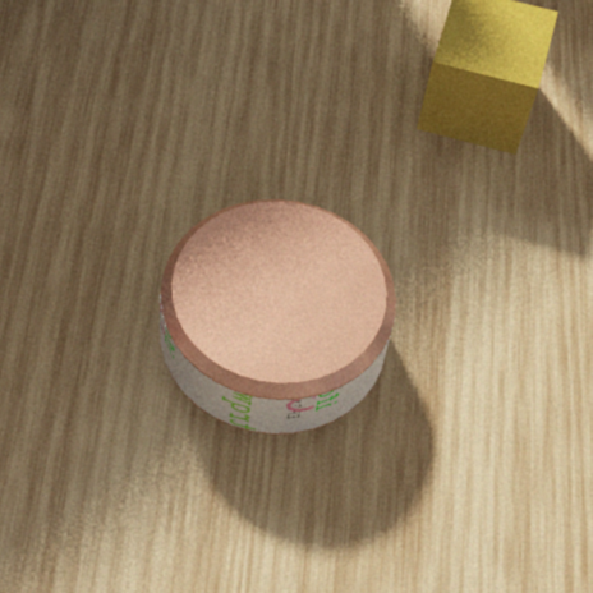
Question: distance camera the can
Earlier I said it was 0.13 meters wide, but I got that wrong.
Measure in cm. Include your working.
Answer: True size ≈ 8.3 cm
Edge pixels: (160, 316), (394, 316)
Size in pixels = 394 − 160 = 234 px
Focal length ≈ 1490 px
Distance = focal length × true size ÷ size in pixels = 1490 × 8.3 ÷ 234 = 52.9 cm
